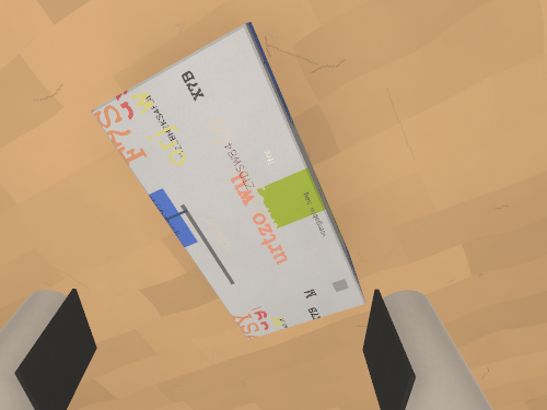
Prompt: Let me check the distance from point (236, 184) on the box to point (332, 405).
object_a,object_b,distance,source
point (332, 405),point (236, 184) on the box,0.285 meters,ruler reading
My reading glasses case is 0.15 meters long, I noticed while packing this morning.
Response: The answer is 0.285 meters.

